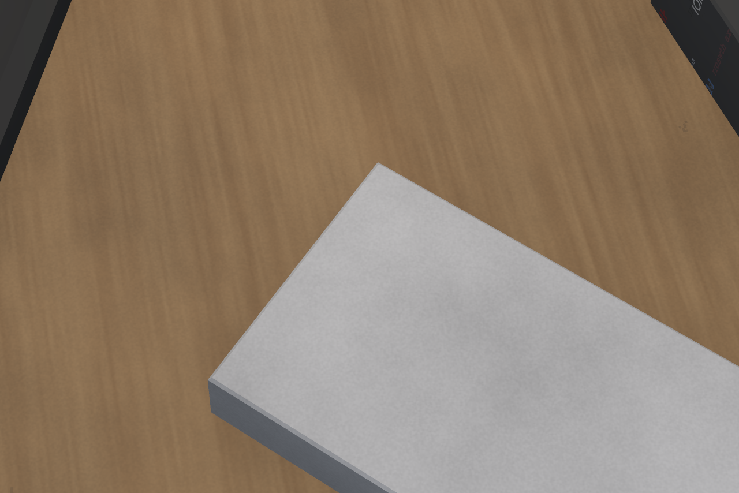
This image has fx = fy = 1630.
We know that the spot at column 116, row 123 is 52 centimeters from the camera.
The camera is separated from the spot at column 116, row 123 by 52 centimeters.
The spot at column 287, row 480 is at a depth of 46 centimeters.
